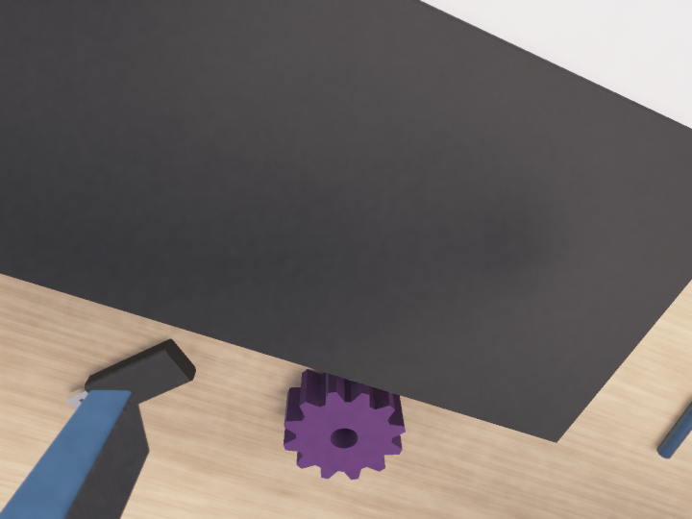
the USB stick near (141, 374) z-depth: 20.8 cm
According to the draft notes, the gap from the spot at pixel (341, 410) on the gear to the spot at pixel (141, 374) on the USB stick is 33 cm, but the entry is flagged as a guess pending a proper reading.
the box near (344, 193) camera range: 14.3 cm
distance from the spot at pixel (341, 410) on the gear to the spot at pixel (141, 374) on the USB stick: 7.9 cm
